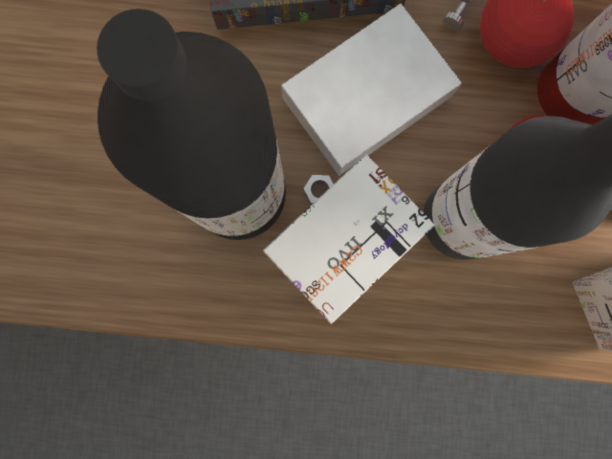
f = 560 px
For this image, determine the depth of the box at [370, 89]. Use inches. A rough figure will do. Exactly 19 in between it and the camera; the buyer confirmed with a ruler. 19 in
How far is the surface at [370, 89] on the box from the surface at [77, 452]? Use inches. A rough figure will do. 43 in
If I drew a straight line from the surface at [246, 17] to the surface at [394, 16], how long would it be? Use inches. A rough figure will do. 5 in
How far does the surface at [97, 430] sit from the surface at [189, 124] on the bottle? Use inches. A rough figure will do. 45 in
